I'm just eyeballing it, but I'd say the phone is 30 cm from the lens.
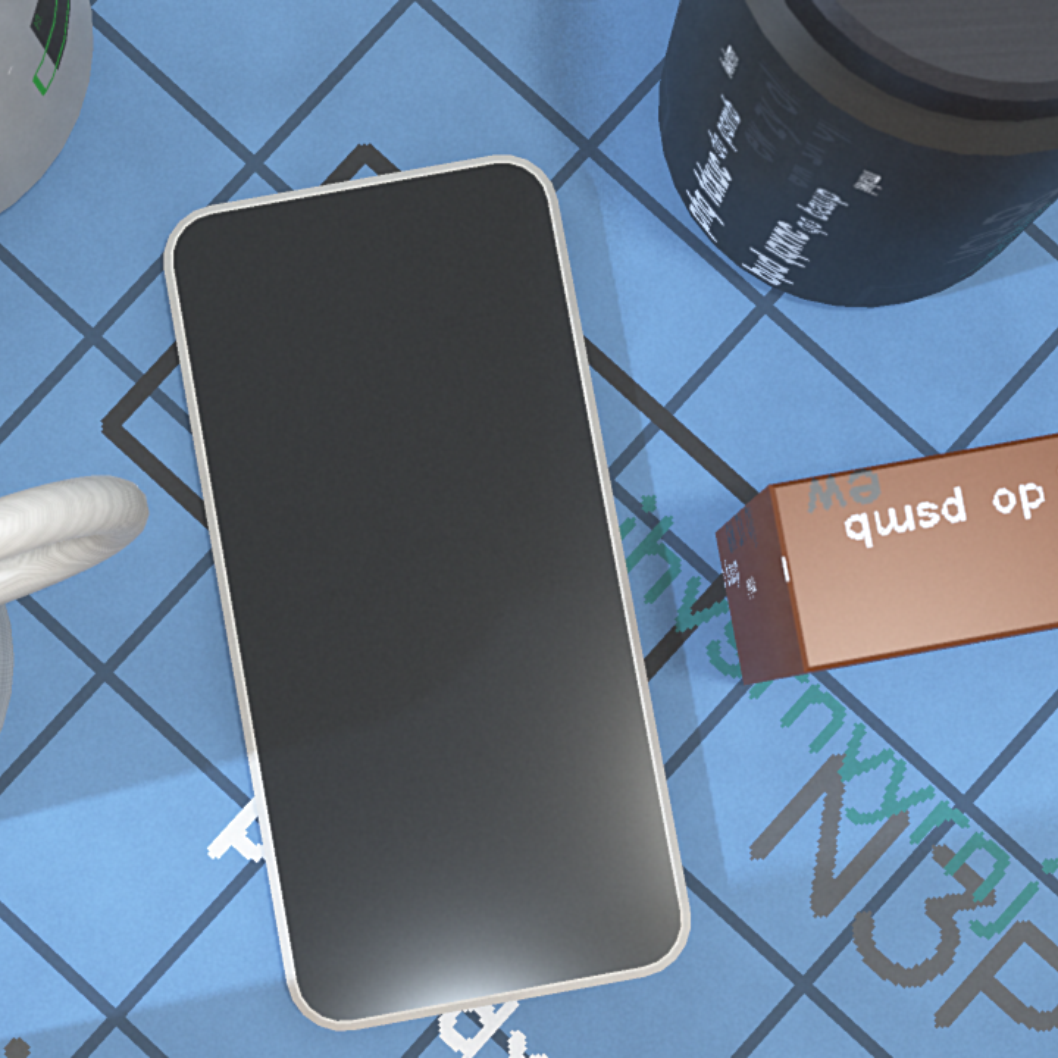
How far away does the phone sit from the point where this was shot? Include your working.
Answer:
Real span ≈ 15.8 cm
Endpoints: (352, 181), (498, 1003)
Span in the image = √((498 - 352)² + (1003 - 181)²) = 835 px
Focal length ≈ 2450 px
Distance = focal length × real span / span in the image = 2450 × 15.8 / 835 = 46.4 cm
